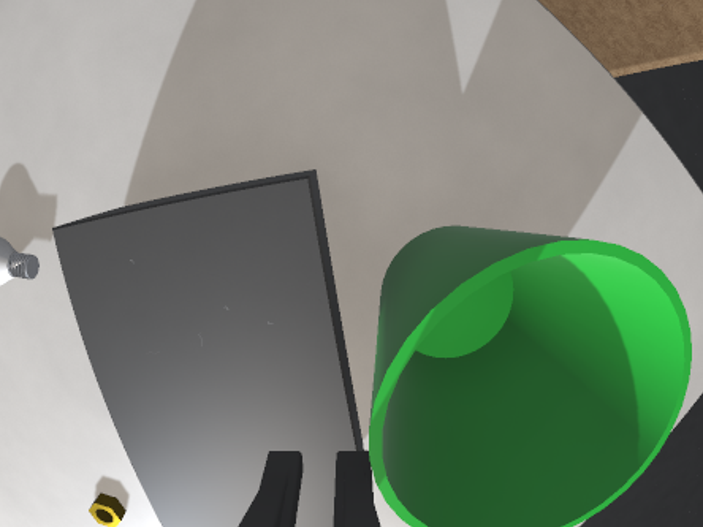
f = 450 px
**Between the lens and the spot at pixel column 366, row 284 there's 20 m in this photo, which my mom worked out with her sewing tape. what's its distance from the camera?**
20 m can't be right. It looks like about 19.8 centimeters.

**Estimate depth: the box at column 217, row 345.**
Close to 13.9 centimeters.

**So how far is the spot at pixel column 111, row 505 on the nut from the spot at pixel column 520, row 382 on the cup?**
About 23.4 centimeters.

